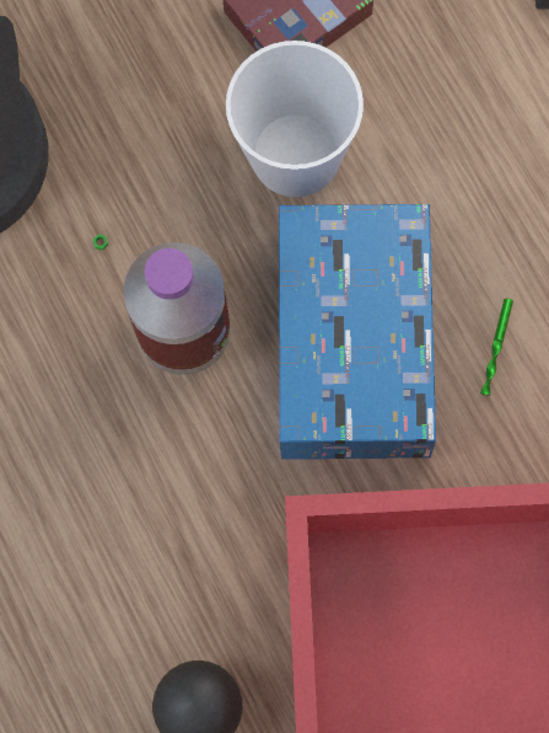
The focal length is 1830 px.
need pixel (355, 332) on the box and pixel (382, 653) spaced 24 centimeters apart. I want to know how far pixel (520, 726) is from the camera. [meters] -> The depth of pixel (520, 726) is 1.207 metres.
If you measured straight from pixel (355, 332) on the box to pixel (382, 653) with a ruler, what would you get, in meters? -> Taking depth into account, pixel (355, 332) on the box and pixel (382, 653) are 0.214 metres apart.
